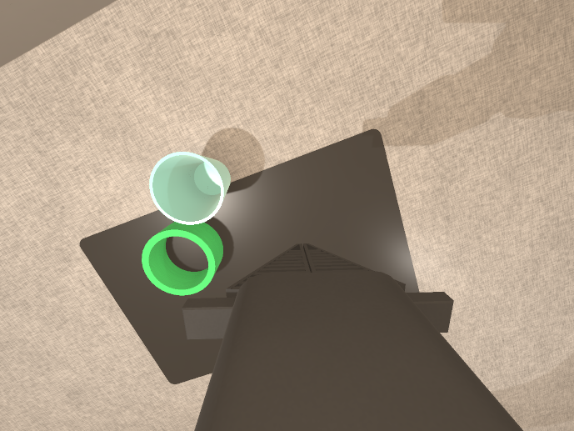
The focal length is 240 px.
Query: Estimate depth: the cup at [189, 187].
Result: 30.8 centimetres.
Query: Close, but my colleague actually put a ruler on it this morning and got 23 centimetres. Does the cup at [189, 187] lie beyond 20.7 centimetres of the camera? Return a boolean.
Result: True
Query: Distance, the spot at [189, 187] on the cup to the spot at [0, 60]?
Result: 48.8 centimetres.
